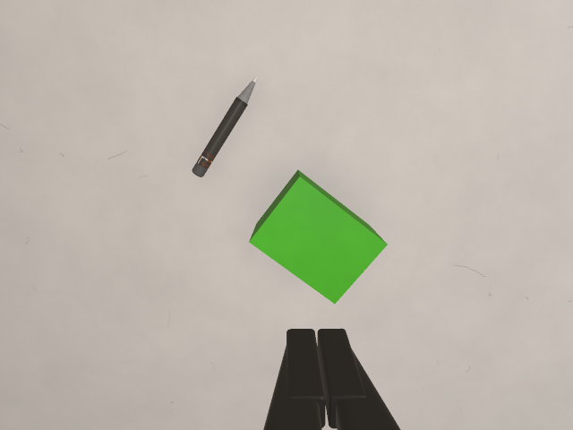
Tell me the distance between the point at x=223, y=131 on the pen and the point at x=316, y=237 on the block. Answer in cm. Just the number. 10
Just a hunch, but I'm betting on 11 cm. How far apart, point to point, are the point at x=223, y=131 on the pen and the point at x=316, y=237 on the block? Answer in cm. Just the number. 10
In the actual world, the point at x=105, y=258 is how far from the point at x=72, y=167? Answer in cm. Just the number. 8
